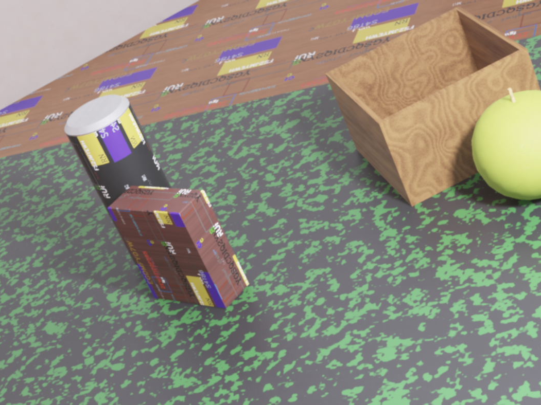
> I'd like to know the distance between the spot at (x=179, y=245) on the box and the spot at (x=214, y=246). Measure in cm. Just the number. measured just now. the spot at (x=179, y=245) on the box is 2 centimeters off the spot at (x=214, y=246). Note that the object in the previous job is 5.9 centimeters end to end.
2
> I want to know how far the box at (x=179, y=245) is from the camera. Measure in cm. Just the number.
77.4
